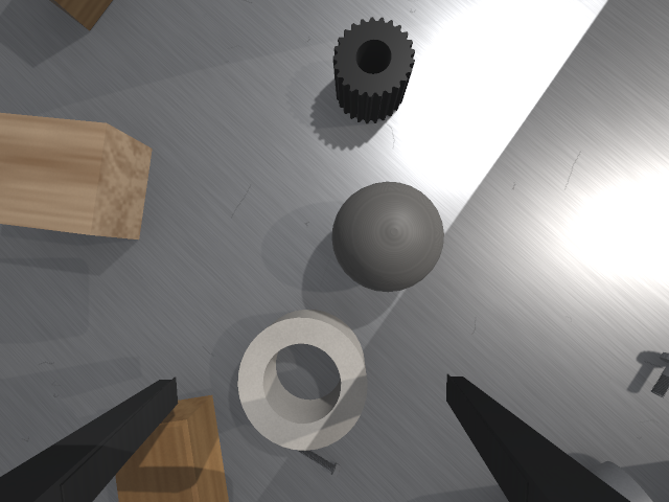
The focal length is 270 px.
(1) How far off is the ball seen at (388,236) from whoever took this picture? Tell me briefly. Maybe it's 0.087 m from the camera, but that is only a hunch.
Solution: About 0.088 m.
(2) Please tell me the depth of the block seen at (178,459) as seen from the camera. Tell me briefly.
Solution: Somewhere near 0.109 m.
